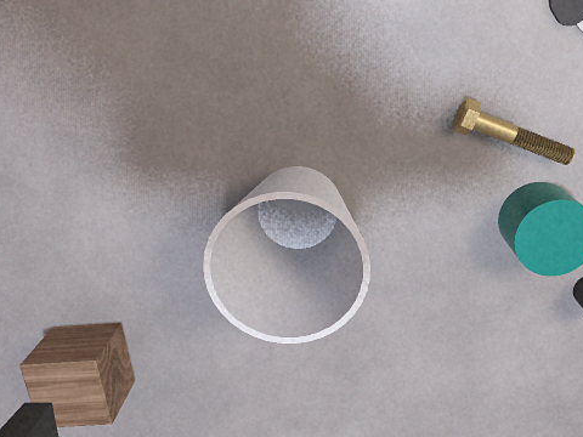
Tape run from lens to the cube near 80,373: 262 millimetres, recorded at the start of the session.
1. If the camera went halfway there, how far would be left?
131 millimetres.
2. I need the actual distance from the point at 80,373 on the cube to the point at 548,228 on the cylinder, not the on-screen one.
213 millimetres.
